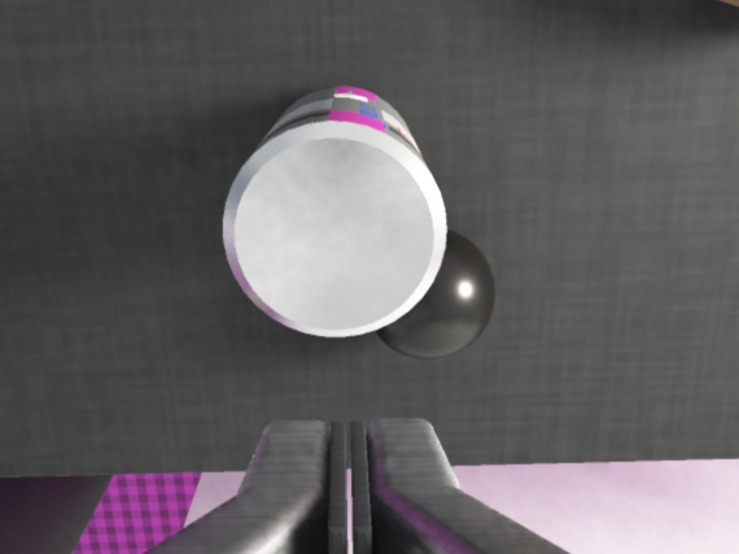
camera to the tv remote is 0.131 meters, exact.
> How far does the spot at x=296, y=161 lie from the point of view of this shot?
The distance between the lens and the spot at x=296, y=161 is 0.2 meters.
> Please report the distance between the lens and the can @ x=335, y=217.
Along the camera's viewing axis, the can @ x=335, y=217 is 0.206 meters out.
